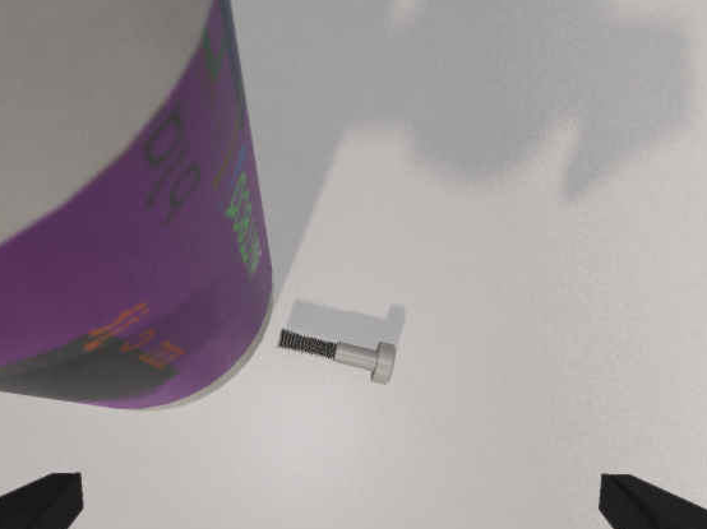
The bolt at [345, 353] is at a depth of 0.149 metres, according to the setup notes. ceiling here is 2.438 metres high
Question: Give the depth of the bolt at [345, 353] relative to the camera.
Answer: No need to estimate: it's 0.149 metres.

